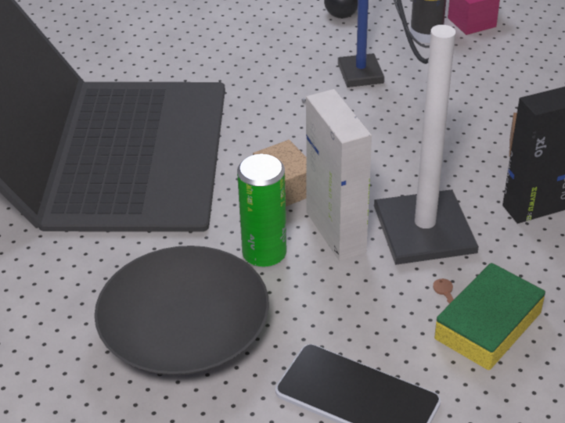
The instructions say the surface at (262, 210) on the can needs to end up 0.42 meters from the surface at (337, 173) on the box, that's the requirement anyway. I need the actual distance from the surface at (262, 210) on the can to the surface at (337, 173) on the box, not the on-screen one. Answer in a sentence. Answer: The 3D distance between the surface at (262, 210) on the can and the surface at (337, 173) on the box comes to 0.093 meters.
